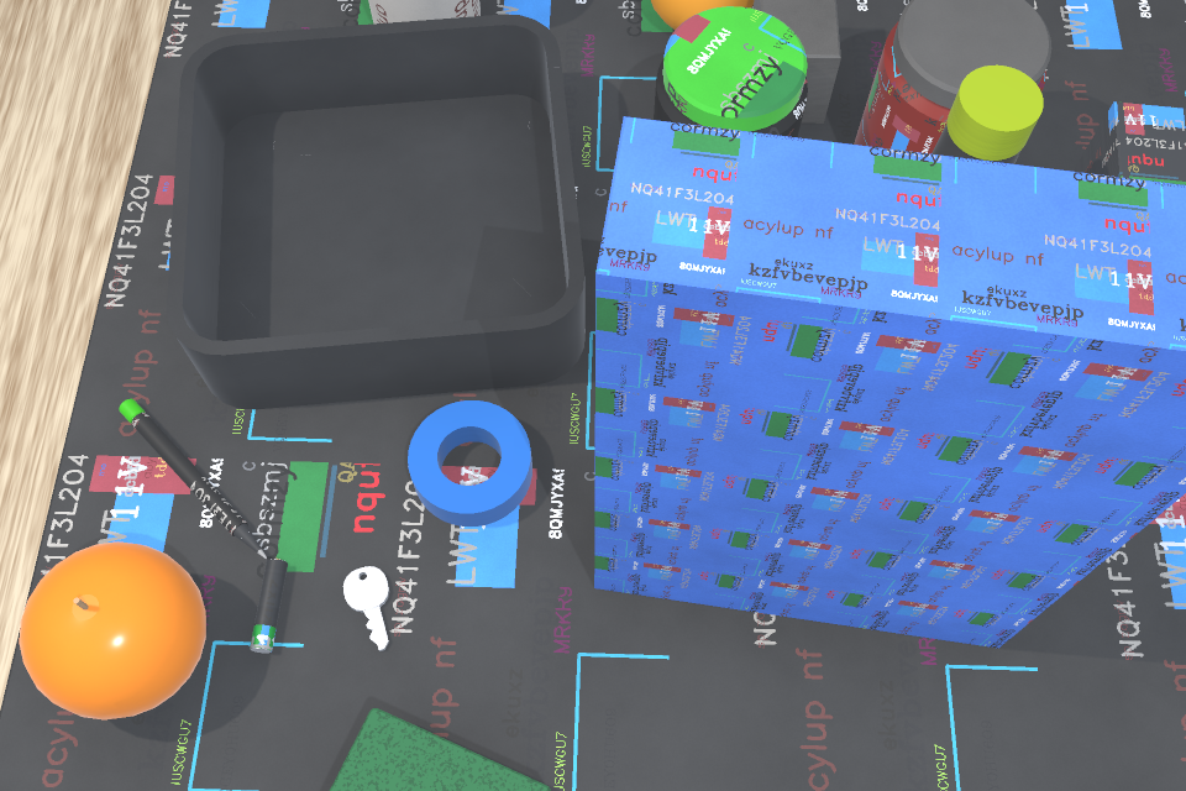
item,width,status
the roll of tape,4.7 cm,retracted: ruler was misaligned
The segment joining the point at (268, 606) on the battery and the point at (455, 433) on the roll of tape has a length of 12.3 cm.
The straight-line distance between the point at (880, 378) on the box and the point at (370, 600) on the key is 31.8 cm.
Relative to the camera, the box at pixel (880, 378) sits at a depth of 36.2 cm.
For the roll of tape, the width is 6.1 cm.
